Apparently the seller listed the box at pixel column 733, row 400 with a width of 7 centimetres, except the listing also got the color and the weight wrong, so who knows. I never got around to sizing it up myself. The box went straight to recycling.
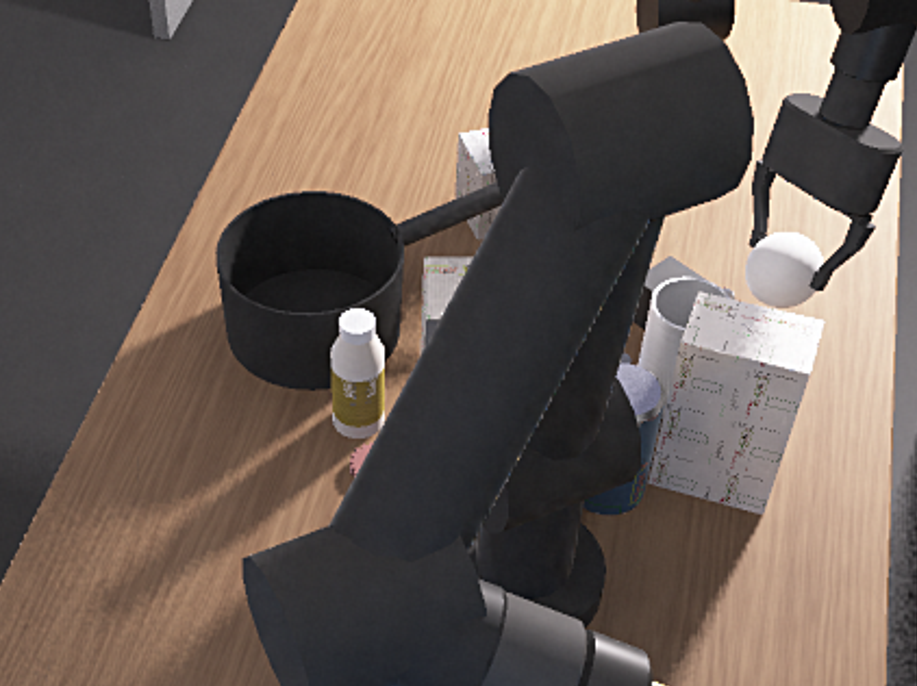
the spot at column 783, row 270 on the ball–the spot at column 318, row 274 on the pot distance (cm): 44
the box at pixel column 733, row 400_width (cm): 10
